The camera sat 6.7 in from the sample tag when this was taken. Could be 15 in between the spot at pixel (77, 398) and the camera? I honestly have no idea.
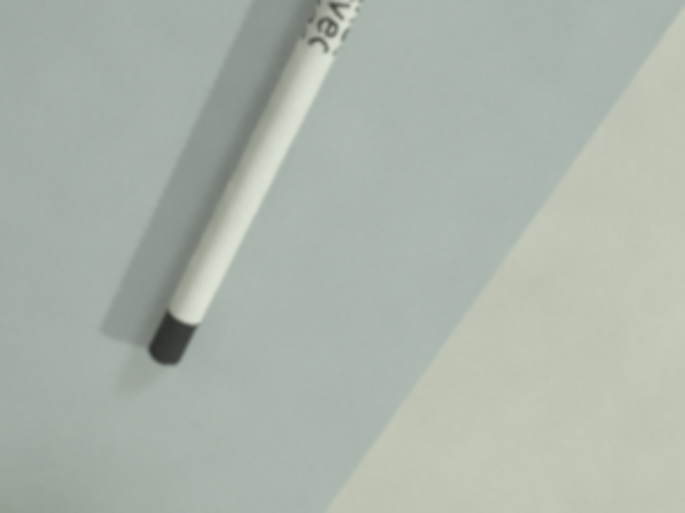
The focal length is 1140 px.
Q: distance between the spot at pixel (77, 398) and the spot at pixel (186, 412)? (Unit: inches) about 1.2 in
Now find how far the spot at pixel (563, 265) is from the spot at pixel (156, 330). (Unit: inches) about 4.2 in
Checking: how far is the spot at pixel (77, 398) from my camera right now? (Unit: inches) about 12.5 in
